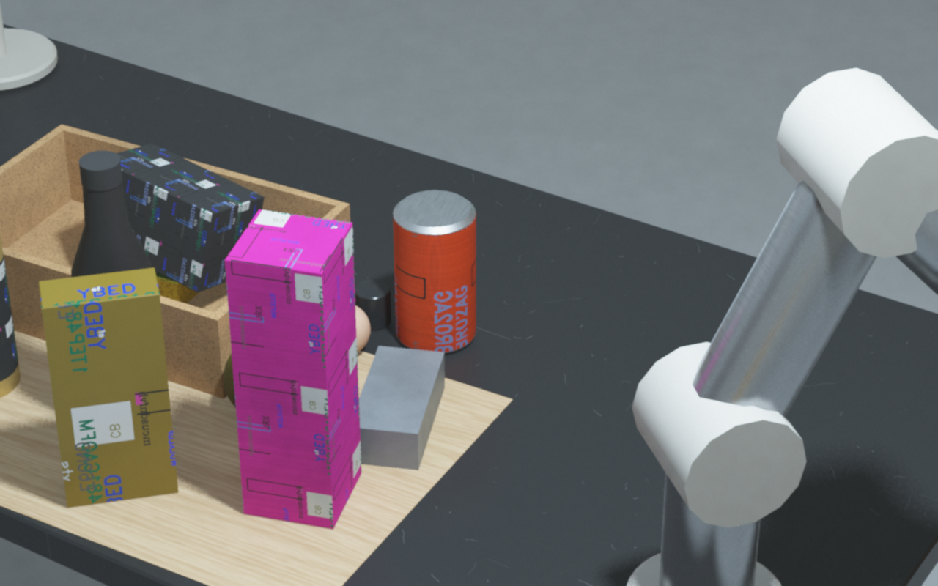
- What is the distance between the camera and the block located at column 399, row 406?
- 1.67 metres.
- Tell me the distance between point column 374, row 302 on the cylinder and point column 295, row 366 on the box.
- 0.28 metres.
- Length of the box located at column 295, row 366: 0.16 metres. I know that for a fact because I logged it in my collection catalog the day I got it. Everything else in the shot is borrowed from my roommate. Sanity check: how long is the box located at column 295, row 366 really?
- 0.16 metres.
